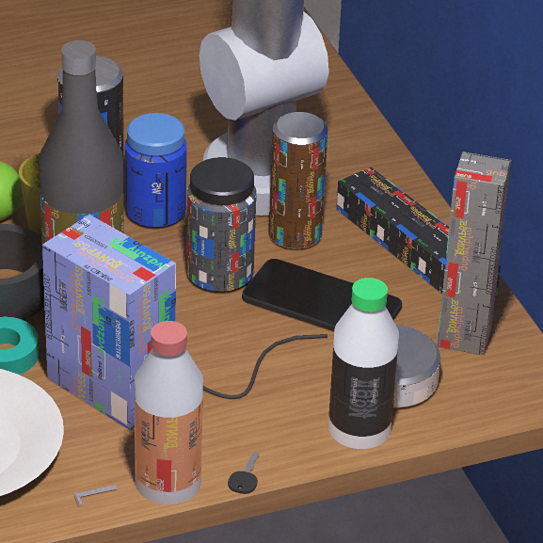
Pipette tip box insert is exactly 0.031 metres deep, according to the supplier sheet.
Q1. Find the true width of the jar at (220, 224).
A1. ~0.06 metres

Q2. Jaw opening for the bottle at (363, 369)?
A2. ~0.06 metres

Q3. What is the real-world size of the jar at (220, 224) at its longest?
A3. ~0.13 metres

